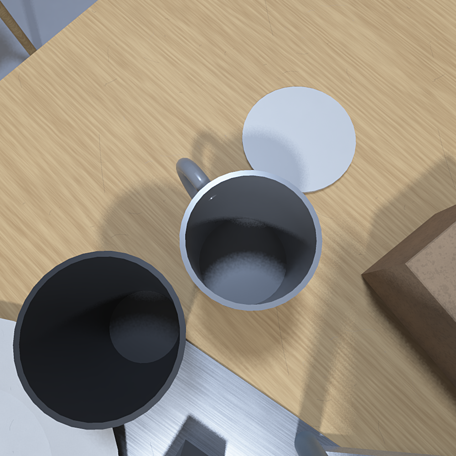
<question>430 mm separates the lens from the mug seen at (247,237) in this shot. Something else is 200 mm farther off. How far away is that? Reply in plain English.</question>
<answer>That would be 630 mm.</answer>
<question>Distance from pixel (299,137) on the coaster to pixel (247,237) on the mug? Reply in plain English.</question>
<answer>Straight line: 136 mm.</answer>
